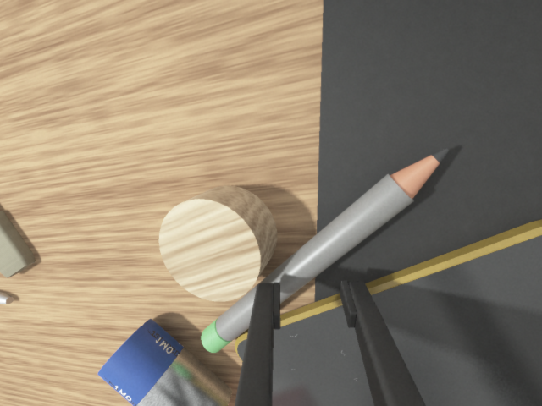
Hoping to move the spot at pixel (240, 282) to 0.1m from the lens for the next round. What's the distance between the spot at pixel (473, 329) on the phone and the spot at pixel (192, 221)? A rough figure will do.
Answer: roughly 0.12m
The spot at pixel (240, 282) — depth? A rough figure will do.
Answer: roughly 0.11m
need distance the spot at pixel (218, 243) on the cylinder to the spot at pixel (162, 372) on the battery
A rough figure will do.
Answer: roughly 0.08m
